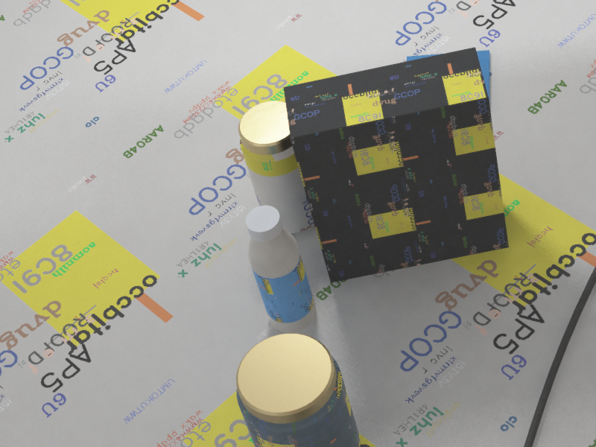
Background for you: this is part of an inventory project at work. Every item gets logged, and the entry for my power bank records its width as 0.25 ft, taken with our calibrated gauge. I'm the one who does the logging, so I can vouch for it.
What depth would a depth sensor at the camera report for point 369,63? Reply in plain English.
The camera sees point 369,63 at a depth of 5.3 ft.

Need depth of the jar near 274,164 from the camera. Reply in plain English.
The depth of the jar near 274,164 is 4.6 ft.

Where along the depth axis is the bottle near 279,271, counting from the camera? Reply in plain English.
Measured from the camera, the bottle near 279,271 is 4.4 ft away.

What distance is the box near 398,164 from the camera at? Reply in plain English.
Measured from the camera, the box near 398,164 is 4.3 ft away.

